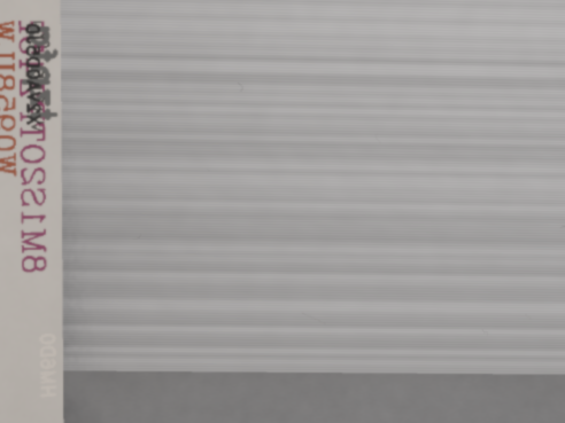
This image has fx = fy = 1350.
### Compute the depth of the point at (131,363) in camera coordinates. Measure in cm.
About 26.9 cm

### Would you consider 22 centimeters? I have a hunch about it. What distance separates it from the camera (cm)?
About 26.9 cm

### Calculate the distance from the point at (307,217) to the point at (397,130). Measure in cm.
About 2.5 cm

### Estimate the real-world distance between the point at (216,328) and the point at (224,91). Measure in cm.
About 4.7 cm

